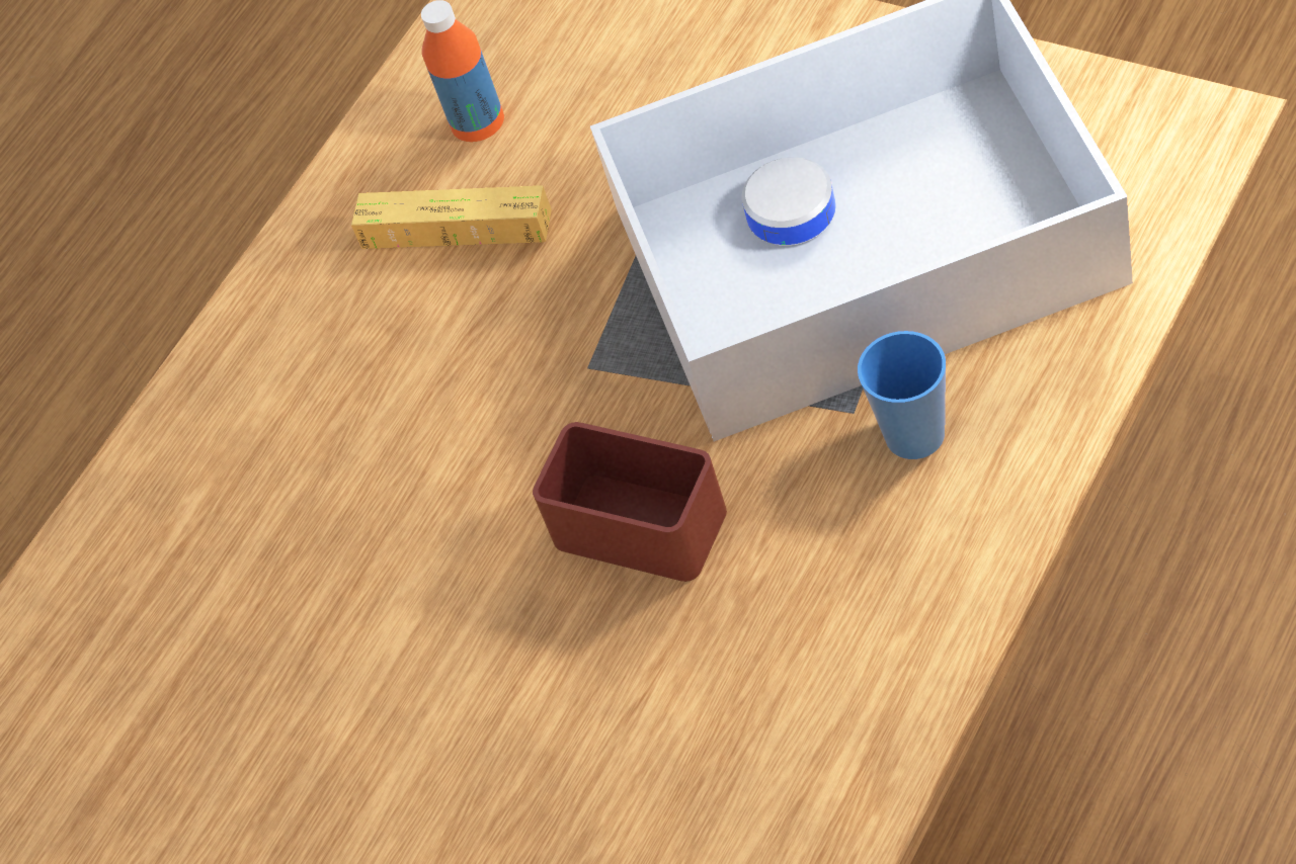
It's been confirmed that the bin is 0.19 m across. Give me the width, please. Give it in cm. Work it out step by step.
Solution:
Actual size ≈ 19.0 cm (your figure)
There's nothing to calculate: the width is 19.0 cm.
